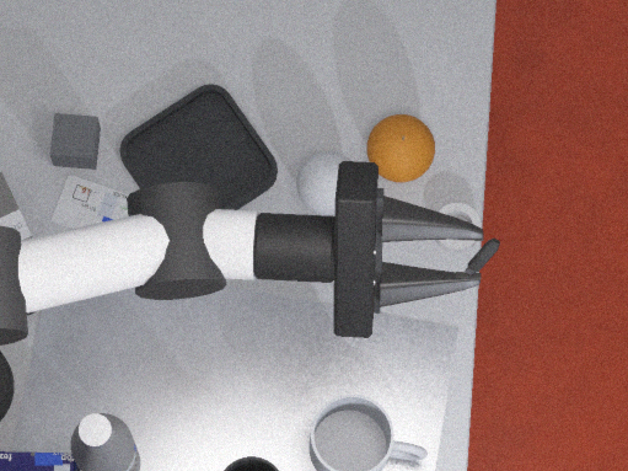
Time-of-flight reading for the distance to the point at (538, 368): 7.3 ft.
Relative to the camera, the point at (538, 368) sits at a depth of 7.3 ft.
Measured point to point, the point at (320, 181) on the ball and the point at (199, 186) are 0.9 ft apart.
